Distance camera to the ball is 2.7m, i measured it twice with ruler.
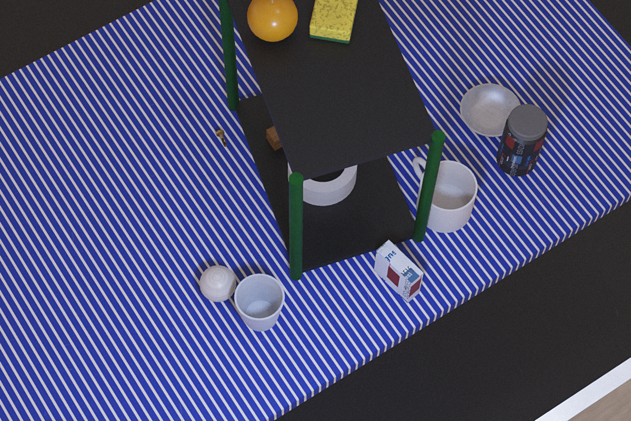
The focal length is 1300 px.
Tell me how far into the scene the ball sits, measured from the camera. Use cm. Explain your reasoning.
Depth ≈ 270.0 cm (as stated)
Answer: 270.0 cm
